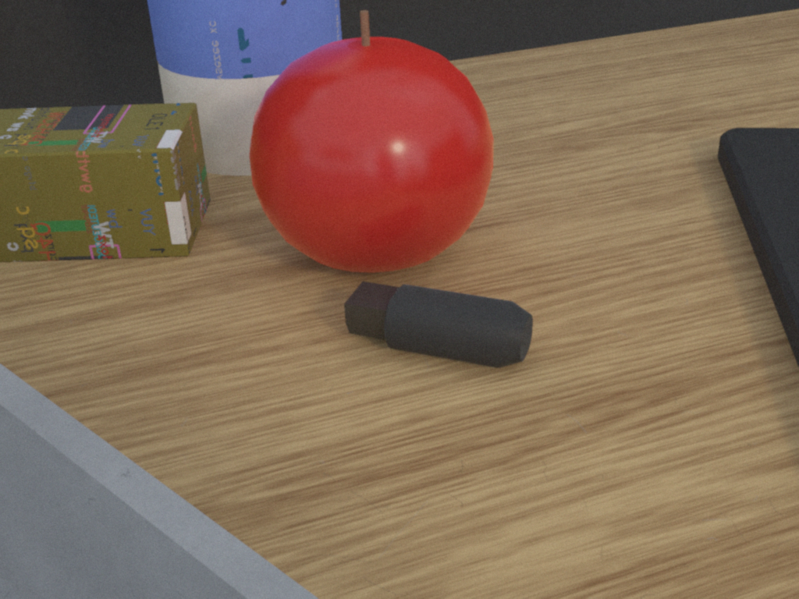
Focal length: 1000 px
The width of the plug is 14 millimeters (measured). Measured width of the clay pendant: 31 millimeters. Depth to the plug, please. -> about 201 millimeters
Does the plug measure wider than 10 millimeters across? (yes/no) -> yes
